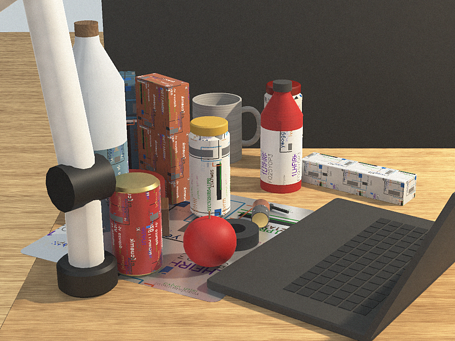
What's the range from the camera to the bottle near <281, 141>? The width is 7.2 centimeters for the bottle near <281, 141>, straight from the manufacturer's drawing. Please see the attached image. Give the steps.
Real span = 7.2 cm, as given
Edges: (261, 136), (302, 136)
Span in the image = 302 - 261 = 41 px
Focal length ≈ 850 px
Distance from the camera = focal length × real span / span in the image = 850 × 7.2 / 41 = 149.3 cm
